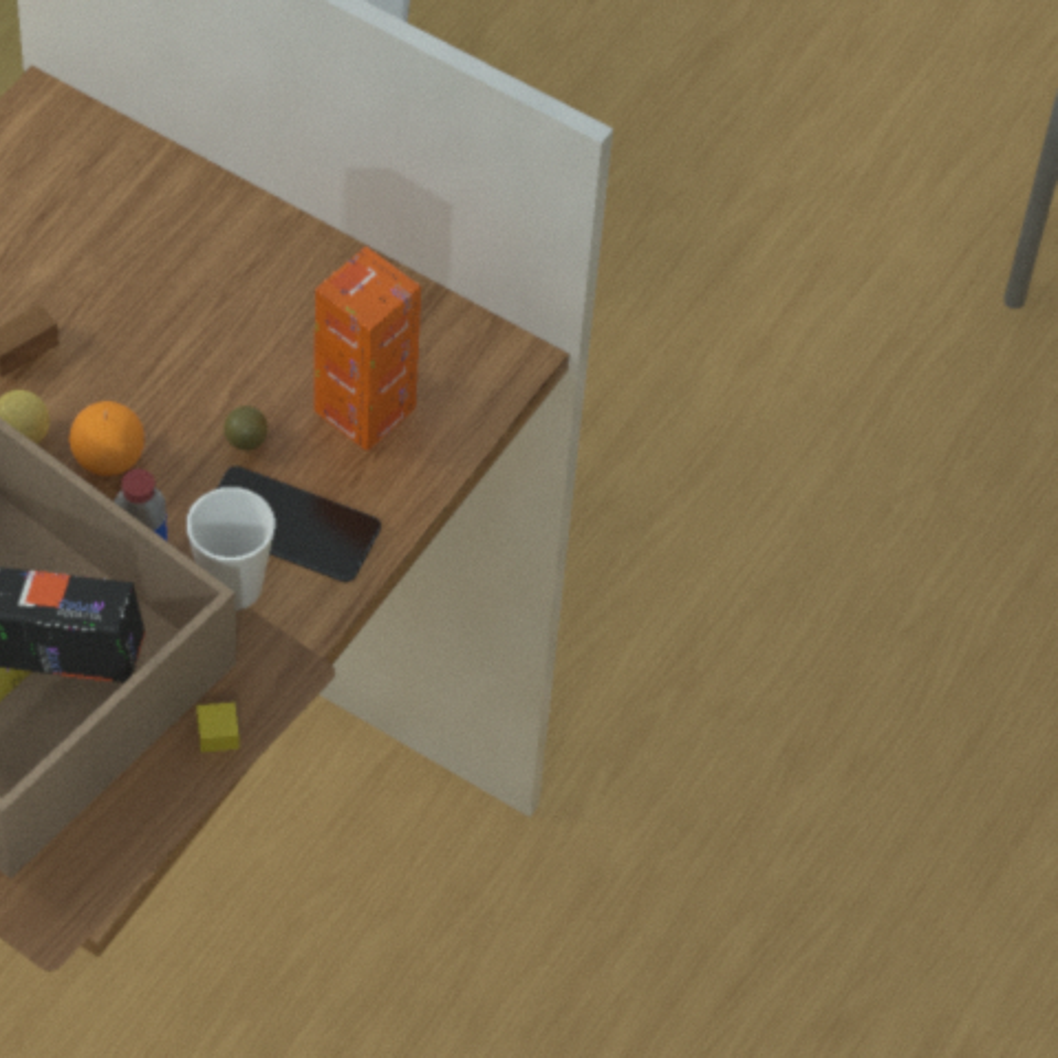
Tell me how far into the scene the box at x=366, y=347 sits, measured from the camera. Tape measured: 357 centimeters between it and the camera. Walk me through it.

Depth ≈ 357.0 cm (your figure)
There's nothing to calculate: the depth is 357.0 cm.
